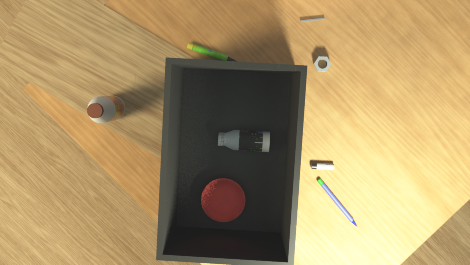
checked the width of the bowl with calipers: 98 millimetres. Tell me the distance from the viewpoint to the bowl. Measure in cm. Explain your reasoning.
True span = 9.8 cm (your figure)
Opposite edges: (201, 200), (245, 200)
Span in the image = 245 - 201 = 44 px
Focal length ≈ 550 px
Distance from the camera = focal length × true span / span in the image = 550 × 9.8 / 44 = 122.5 cm
